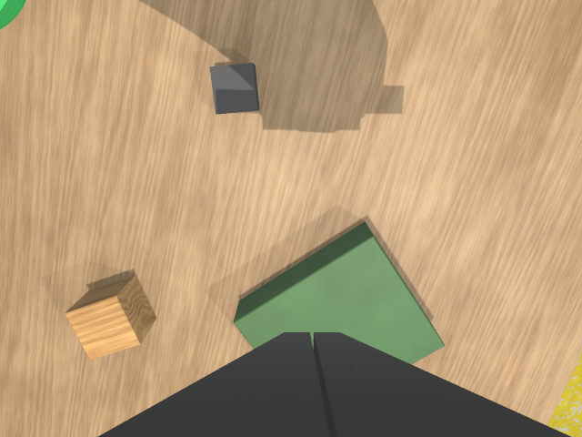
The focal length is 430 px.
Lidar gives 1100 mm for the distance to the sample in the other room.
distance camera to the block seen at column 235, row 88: 276 mm
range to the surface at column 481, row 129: 301 mm
